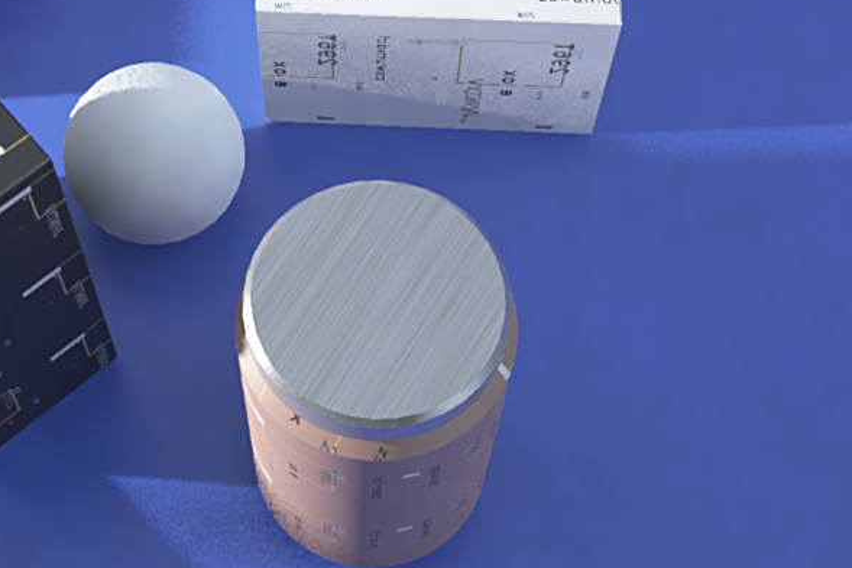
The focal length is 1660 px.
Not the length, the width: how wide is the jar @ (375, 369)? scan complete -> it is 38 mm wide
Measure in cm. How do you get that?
Real size ≈ 3.8 cm (as stated)
Answer: 3.8 cm
